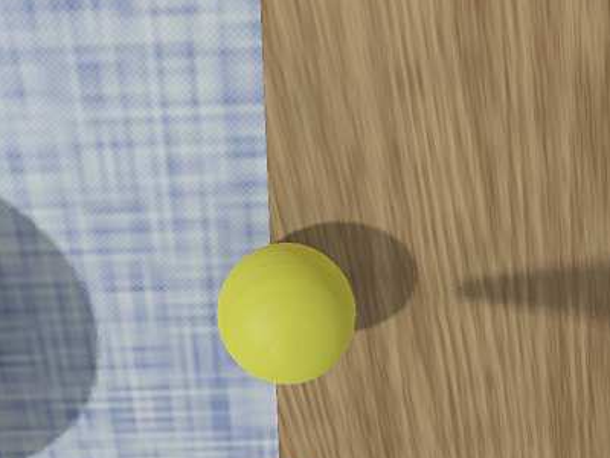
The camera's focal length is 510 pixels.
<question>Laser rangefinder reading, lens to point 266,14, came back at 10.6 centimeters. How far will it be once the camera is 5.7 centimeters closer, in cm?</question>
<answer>4.9 centimeters.</answer>
